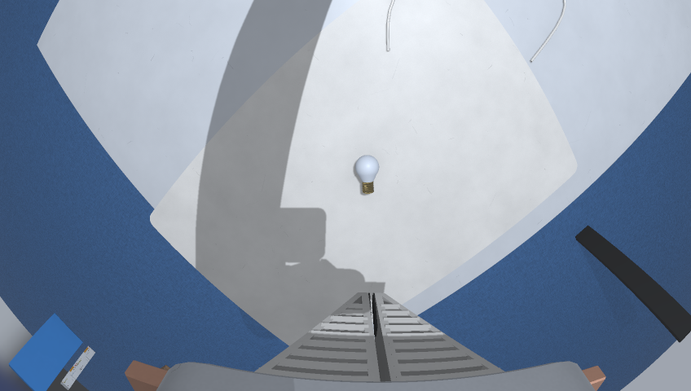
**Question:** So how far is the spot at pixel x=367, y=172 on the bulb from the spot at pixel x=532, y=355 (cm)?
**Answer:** 231.5 centimetres

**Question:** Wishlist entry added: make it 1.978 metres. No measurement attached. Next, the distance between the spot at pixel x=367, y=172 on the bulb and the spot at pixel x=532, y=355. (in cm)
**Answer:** 231.5 centimetres

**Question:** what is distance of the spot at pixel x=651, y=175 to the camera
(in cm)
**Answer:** 123.8 centimetres

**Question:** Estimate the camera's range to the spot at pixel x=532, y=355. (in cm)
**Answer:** 175 centimetres

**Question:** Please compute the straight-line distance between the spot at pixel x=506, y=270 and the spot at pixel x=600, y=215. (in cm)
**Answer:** 67.9 centimetres

